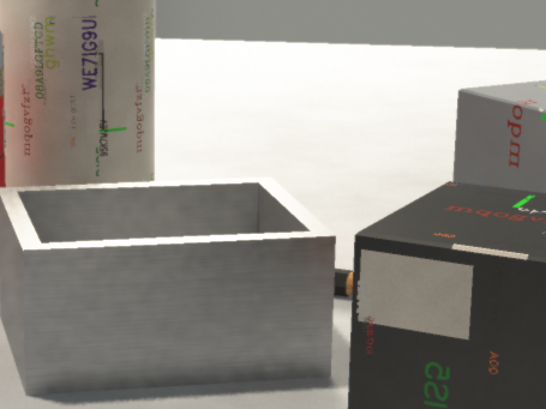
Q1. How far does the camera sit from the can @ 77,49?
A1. 26.6 inches.

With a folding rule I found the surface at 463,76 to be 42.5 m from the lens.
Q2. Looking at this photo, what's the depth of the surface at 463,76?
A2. About 42.5 inches, going by the photo. Is 42.5 m a typo?

